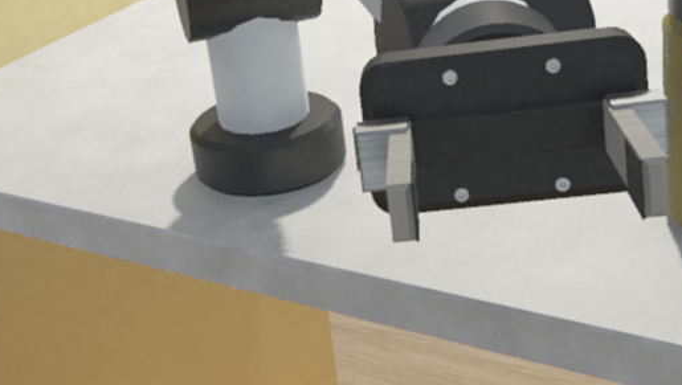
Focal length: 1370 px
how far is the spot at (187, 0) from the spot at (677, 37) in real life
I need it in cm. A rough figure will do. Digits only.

27

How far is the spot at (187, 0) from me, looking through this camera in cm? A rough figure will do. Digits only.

78

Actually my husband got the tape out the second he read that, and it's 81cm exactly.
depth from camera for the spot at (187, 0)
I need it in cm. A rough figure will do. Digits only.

81

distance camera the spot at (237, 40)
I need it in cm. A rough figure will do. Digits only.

84

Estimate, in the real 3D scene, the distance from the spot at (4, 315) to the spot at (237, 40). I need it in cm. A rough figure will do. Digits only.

49

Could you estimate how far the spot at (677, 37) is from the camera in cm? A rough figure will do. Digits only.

71

